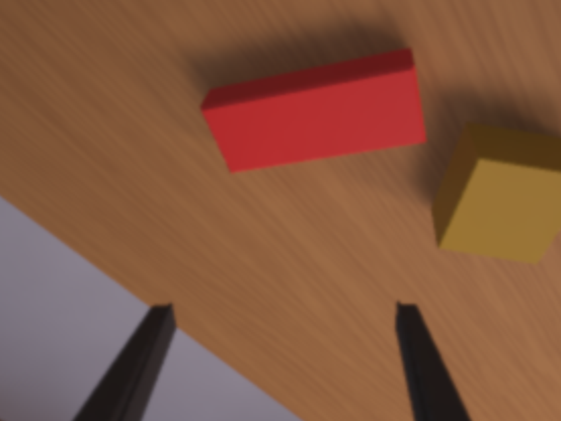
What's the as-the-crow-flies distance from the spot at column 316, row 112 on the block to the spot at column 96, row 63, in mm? approx. 94 mm
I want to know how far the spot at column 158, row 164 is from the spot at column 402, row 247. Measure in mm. approx. 129 mm
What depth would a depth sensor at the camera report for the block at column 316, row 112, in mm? approx. 162 mm
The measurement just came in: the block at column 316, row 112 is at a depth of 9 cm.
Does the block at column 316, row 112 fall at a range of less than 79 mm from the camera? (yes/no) no
